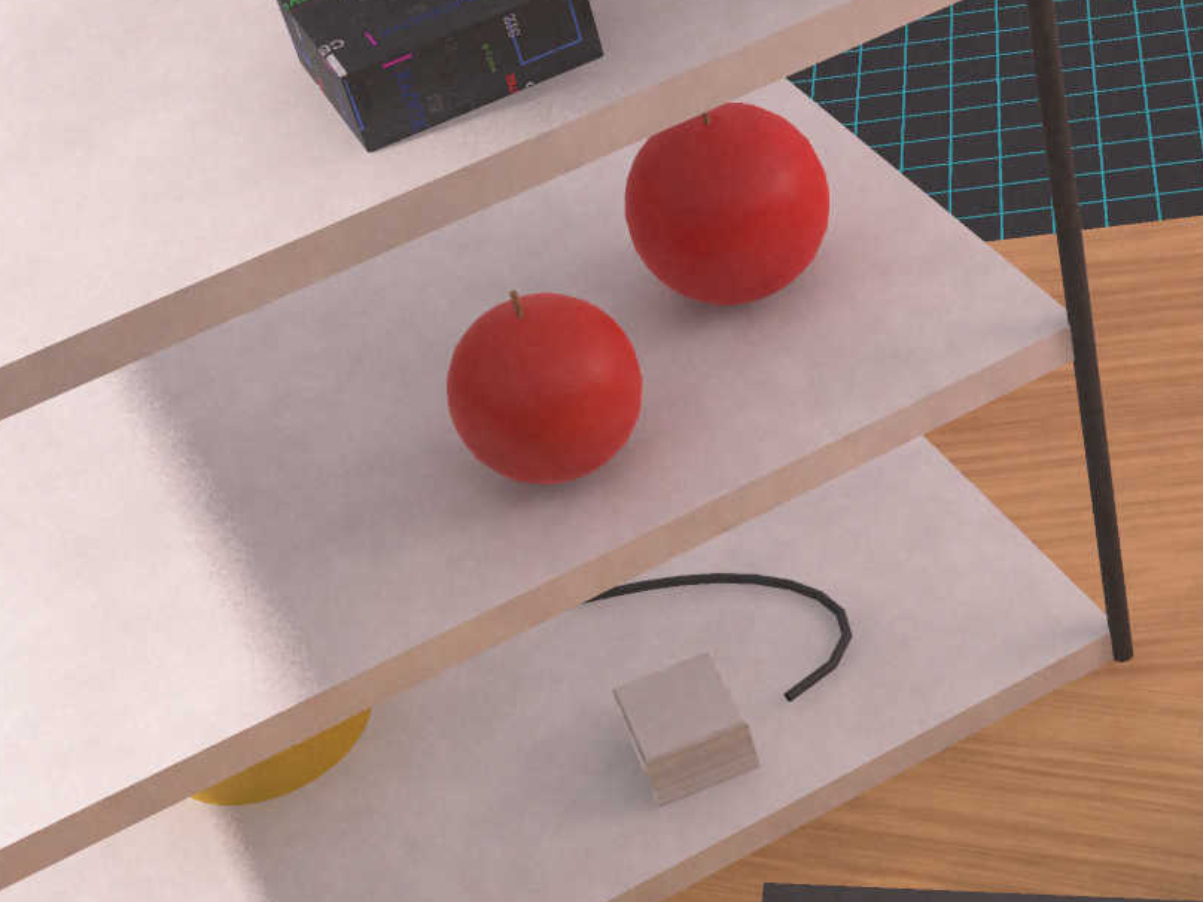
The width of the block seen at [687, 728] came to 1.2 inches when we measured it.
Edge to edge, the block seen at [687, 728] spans 1.2 inches.
